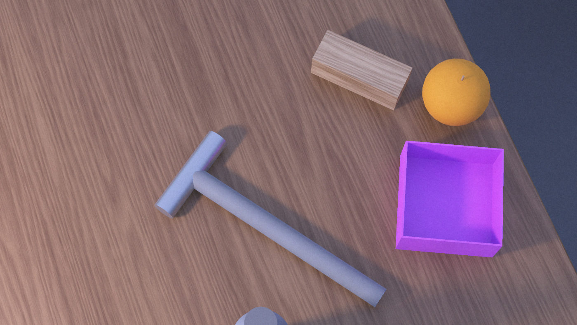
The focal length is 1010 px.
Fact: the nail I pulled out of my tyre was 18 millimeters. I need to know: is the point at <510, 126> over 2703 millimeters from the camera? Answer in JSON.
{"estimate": false}
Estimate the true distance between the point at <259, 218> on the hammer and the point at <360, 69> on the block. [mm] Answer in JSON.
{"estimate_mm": 217}
